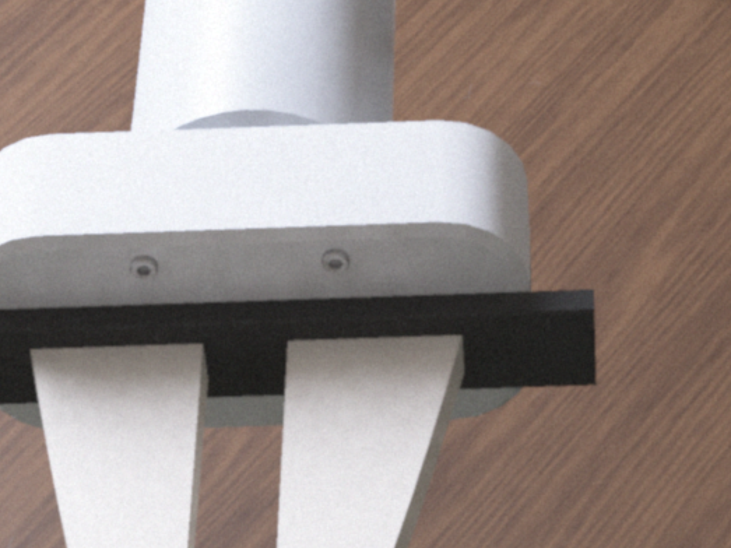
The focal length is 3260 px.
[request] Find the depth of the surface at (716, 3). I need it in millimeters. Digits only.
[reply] 1124
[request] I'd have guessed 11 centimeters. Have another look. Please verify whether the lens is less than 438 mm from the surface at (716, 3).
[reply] no
